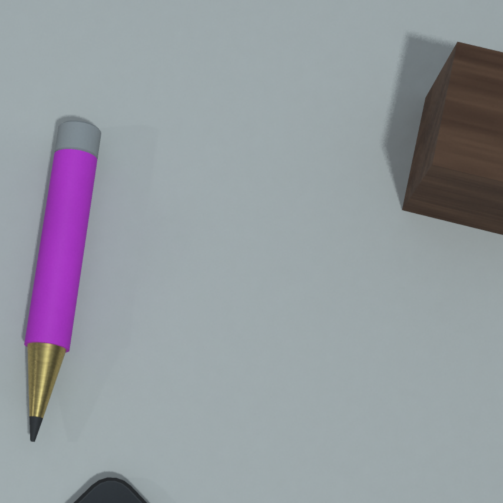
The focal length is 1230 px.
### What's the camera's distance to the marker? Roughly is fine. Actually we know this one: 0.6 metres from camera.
The camera is 0.6 metres from the marker.

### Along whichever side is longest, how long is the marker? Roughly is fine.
It's 0.16 metres long.

